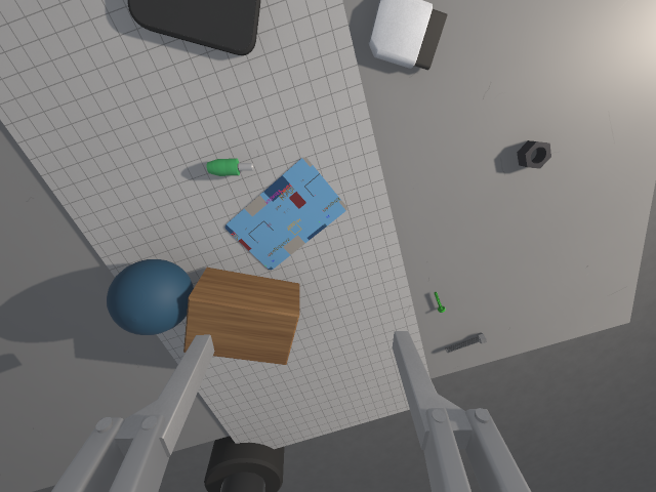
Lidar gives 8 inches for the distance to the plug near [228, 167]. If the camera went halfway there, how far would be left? 4 inches.
